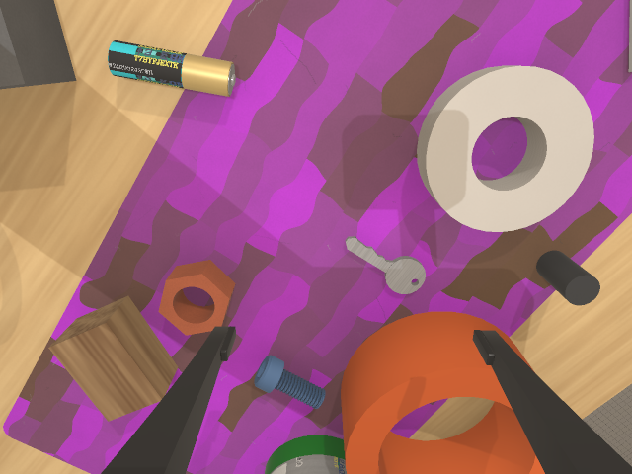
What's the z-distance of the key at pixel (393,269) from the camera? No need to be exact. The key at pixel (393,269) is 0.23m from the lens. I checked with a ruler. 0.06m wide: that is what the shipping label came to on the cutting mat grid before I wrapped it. That's 0.23m.
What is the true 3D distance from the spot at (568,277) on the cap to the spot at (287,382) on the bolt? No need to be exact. 0.15m
